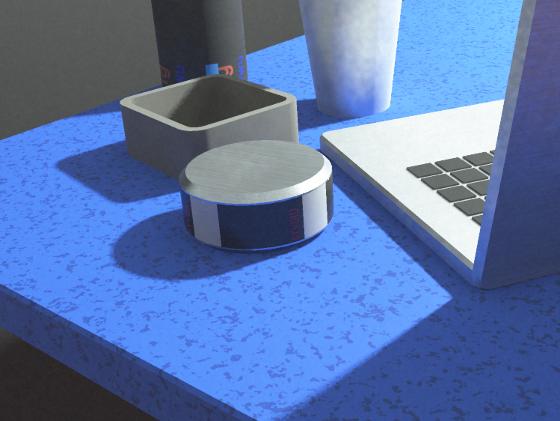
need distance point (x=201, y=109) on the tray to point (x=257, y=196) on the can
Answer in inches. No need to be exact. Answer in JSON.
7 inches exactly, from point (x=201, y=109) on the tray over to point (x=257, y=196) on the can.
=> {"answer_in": 7}
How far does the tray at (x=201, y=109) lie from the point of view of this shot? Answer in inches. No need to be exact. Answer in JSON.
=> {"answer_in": 20}
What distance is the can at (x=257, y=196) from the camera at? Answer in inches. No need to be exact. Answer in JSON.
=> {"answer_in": 14}
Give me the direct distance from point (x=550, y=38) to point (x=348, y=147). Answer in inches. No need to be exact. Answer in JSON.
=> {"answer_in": 8}
